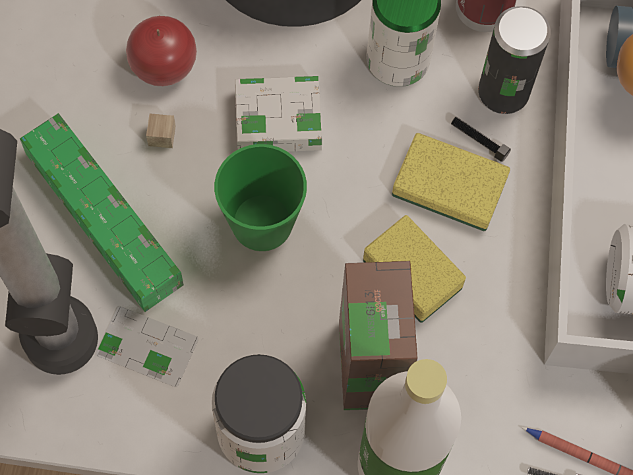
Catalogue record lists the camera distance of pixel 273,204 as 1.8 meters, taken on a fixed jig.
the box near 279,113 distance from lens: 1.81 meters.
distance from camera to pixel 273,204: 1.8 meters.
